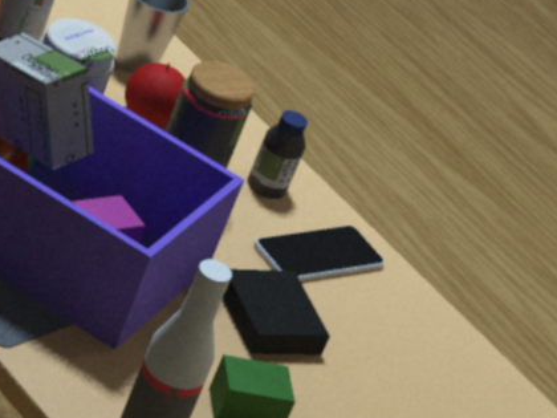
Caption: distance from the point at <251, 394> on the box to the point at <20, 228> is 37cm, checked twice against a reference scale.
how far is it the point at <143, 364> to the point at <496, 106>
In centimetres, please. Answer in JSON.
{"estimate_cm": 291}
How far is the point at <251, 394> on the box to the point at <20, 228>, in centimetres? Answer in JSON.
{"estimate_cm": 37}
